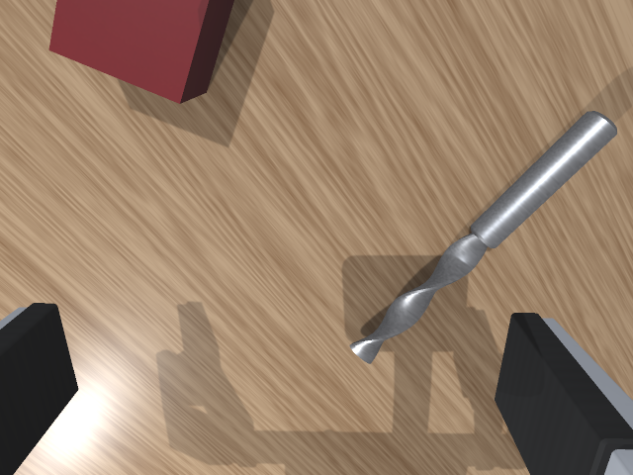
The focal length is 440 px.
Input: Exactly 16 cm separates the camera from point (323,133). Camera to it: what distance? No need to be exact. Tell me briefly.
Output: 16 cm from the camera.
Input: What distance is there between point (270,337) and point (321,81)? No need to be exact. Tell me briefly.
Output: It comes to 11 cm.
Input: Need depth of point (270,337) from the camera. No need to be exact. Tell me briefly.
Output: 20 cm.
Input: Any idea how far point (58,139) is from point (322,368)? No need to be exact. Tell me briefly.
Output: It comes to 14 cm.
